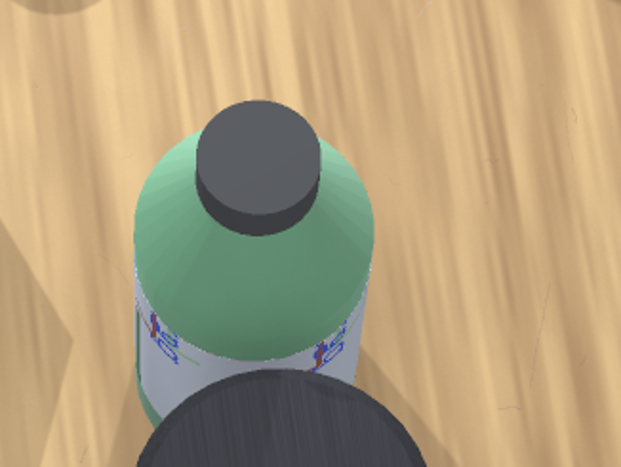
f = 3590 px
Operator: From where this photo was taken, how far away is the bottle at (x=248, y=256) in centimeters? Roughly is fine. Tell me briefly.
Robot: It's about 87 cm away.
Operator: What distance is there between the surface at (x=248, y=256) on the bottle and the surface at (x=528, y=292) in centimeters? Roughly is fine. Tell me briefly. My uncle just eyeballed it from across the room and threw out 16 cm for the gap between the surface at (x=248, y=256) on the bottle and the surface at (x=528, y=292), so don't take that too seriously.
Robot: 15 cm or so.
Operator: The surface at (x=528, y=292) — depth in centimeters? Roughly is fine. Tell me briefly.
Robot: I'd say 100 cm.
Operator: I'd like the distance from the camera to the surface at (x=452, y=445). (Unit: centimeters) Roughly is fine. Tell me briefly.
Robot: The camera is 98 cm from the surface at (x=452, y=445).
